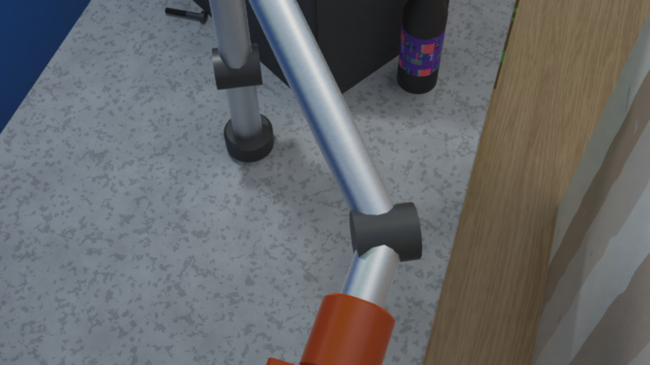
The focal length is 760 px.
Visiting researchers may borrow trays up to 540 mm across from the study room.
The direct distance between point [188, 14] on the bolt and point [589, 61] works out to 1318 mm.
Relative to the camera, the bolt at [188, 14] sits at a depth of 1203 mm.
